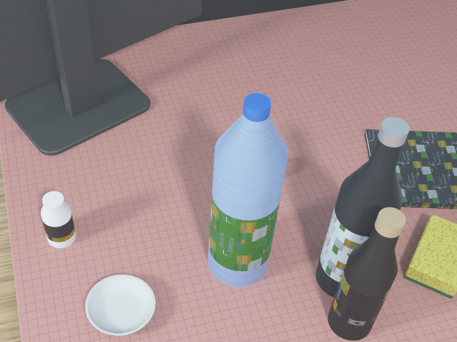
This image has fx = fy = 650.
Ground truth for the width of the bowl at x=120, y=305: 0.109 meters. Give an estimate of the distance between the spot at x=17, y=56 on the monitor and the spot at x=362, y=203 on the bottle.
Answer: Roughly 0.659 meters
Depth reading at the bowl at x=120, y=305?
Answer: Roughly 1.038 meters
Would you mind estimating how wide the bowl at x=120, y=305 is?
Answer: 0.109 meters
